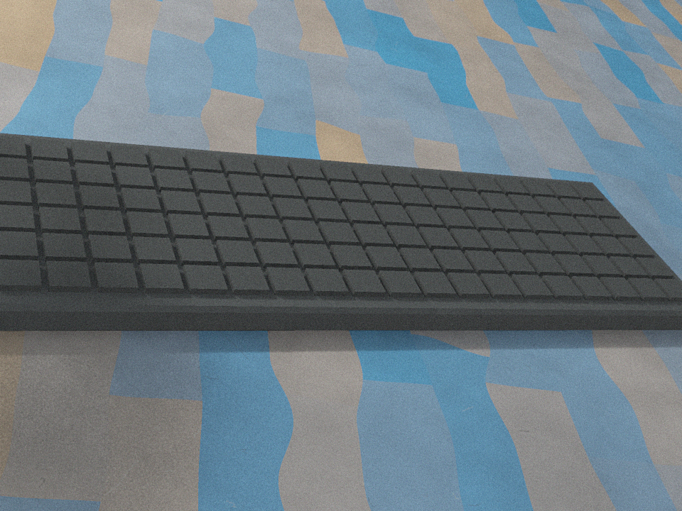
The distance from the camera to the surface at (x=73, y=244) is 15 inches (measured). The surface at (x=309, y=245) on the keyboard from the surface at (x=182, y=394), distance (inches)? 4.2 inches
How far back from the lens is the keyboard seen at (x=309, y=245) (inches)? 16.9 inches
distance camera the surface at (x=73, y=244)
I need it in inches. 15 inches
